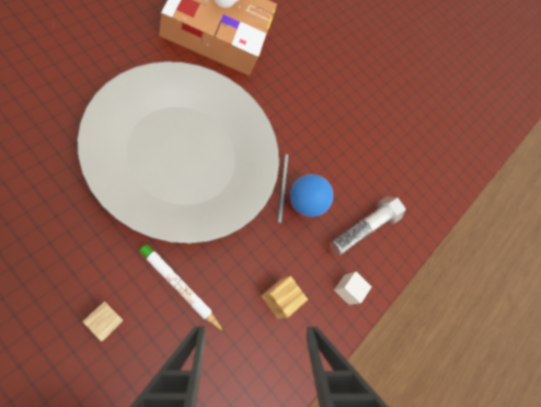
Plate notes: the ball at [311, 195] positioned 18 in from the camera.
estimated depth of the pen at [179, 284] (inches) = 16
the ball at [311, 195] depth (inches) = 18
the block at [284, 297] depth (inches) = 16.6
